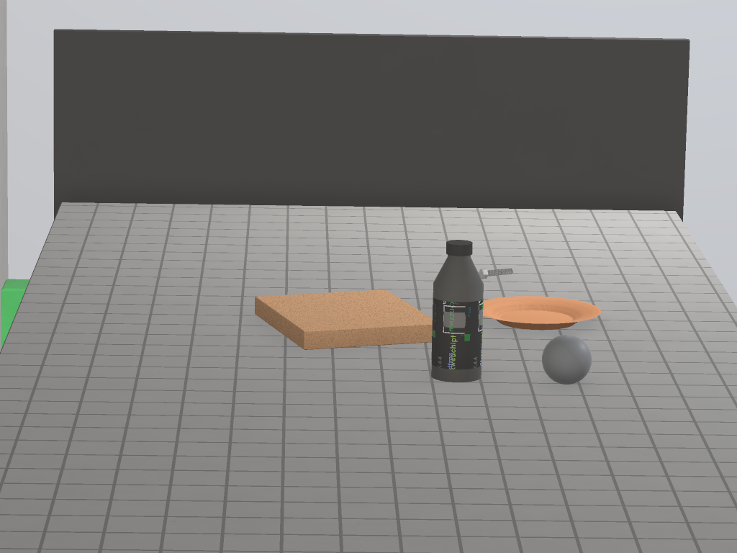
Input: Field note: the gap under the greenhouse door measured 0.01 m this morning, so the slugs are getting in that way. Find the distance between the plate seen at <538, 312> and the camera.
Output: 3.92 m.
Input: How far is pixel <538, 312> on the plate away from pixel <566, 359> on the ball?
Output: 0.39 m.
